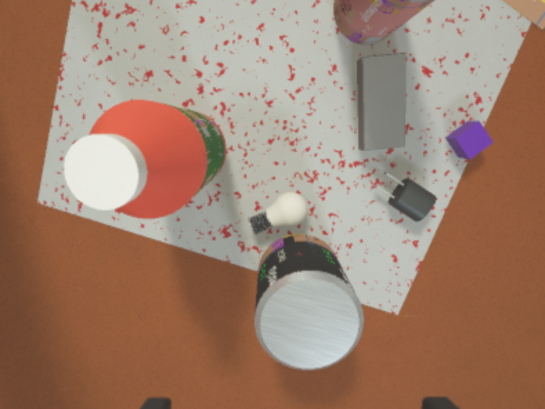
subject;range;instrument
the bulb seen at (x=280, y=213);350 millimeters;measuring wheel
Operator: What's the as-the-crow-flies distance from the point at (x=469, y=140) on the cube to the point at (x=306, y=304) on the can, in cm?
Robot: 19.1 centimetres
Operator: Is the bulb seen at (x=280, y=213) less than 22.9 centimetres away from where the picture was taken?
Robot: No
